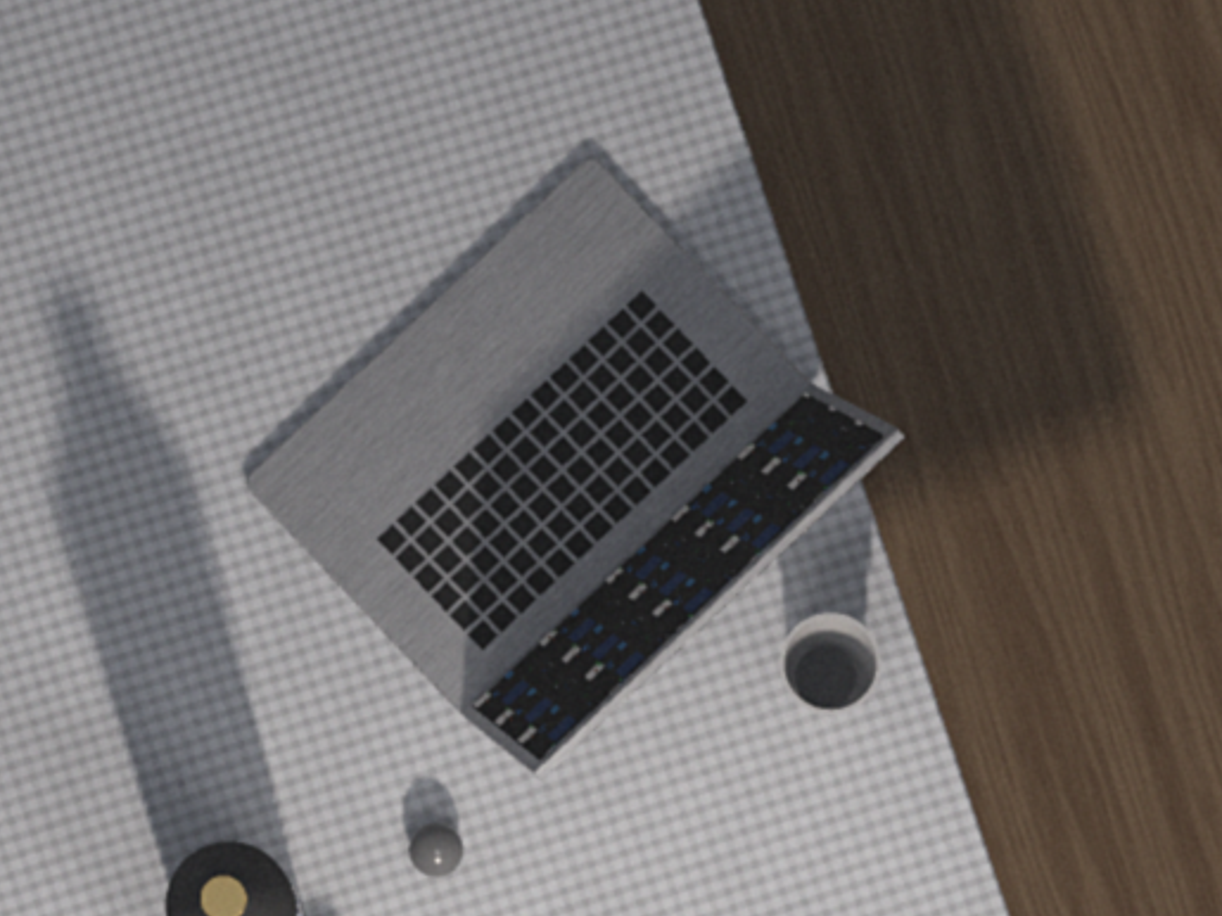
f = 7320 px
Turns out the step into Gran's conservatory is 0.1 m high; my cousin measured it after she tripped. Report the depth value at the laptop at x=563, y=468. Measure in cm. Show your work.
Real span ≈ 34.6 cm
Endpoints: (385, 635), (734, 307)
Apparent span = sqrt((734 - 385)^2 + (635 - 307)^2) = 479 px
Distance = focal length * real span / apparent span = 7320 * 34.6 / 479 = 528.8 cm
